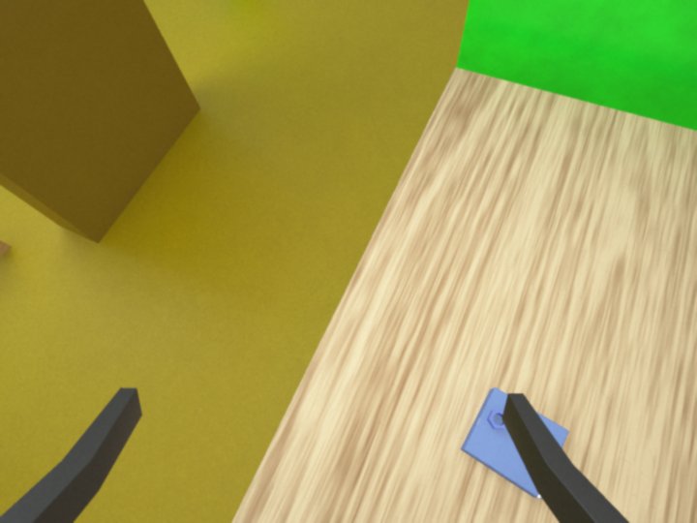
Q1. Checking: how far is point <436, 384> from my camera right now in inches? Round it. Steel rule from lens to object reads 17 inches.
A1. The depth is 17 inches.

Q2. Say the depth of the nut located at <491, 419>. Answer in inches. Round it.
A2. The depth is 15 inches.

